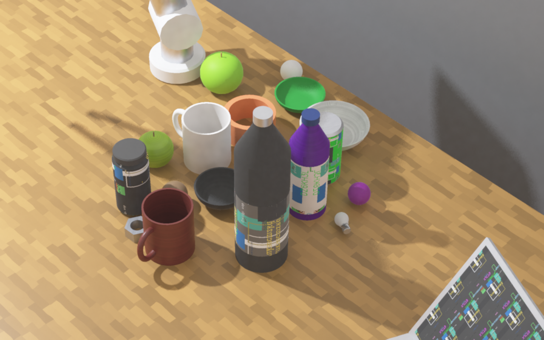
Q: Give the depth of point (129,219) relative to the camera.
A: 2.05 m
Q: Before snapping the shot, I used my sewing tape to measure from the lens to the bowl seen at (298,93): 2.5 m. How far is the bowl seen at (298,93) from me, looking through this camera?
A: 2.5 m
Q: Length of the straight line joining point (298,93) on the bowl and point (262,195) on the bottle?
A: 0.53 m
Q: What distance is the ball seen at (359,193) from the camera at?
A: 2.25 m
